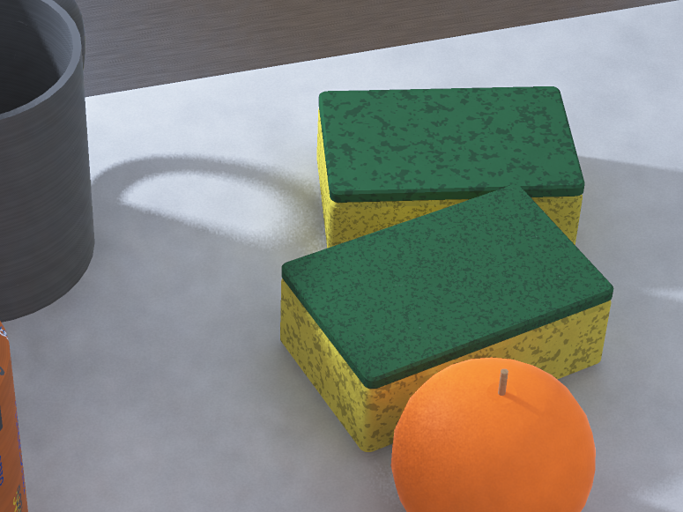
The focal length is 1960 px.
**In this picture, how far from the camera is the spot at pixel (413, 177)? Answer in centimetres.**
76.8 cm.

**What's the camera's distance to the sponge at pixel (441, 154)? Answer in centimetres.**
77.9 cm.

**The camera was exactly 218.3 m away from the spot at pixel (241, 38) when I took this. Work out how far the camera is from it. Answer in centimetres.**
I think there's been a mix-up: it looks like 218.3 cm, not 218.3 m.

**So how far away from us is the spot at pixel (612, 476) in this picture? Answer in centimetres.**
70.3 cm.

